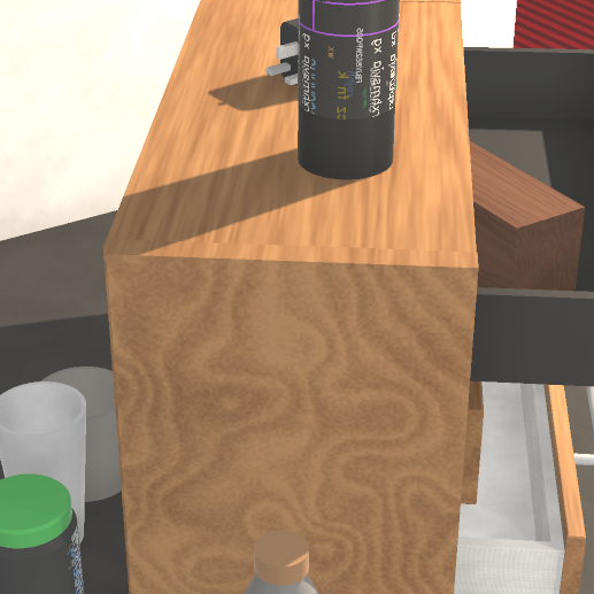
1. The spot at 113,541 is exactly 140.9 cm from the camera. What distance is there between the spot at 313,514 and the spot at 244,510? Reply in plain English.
It comes to 5.7 cm.
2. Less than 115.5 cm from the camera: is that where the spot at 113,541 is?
no
